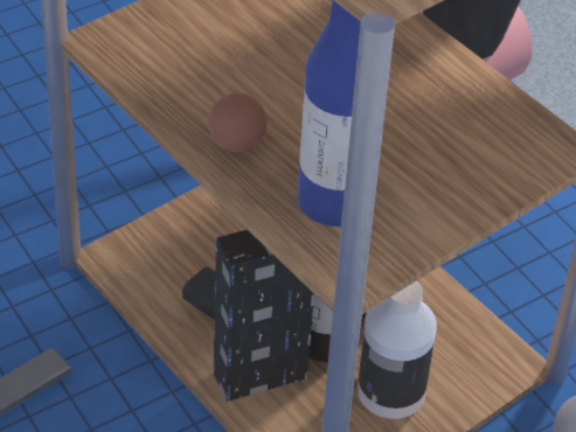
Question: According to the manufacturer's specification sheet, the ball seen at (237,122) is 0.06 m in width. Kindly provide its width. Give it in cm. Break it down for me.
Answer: Real size ~ 6.0 cm (your figure)
There's nothing to calculate: the width is 6.0 cm.
